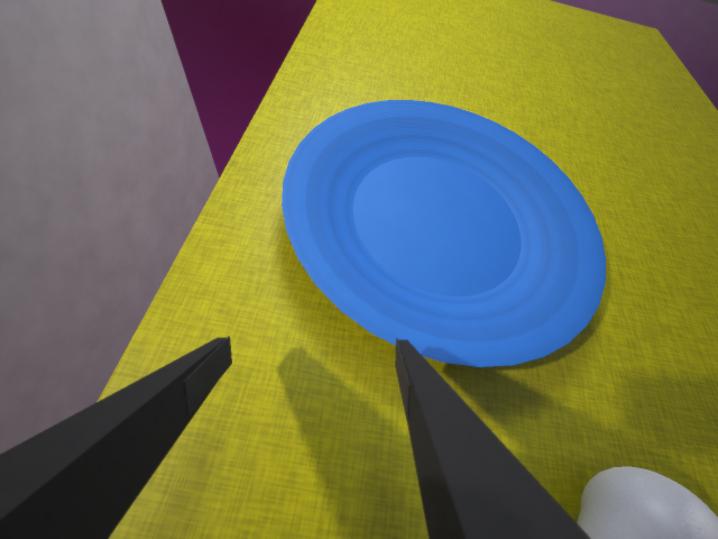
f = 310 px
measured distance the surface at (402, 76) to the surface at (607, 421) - 33.4 cm.
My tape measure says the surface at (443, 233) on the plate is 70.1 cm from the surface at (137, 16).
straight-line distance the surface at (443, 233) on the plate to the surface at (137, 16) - 70.1 cm.
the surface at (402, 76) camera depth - 31.8 cm.
